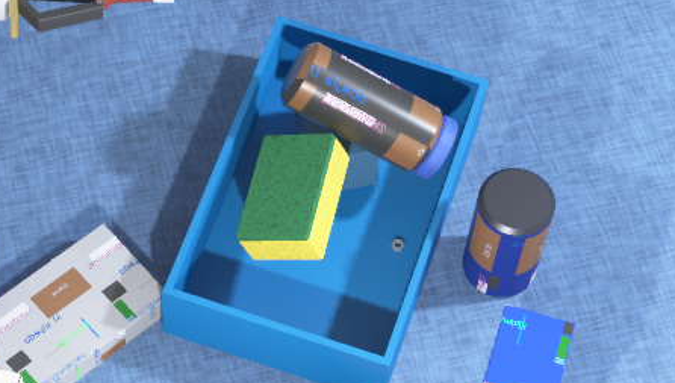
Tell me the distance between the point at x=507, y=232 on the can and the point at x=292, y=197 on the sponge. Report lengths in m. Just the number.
0.18
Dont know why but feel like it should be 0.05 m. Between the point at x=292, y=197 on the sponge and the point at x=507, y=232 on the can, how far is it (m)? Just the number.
0.18
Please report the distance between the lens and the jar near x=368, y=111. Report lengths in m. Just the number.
1.84
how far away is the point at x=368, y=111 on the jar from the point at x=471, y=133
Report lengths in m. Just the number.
0.12
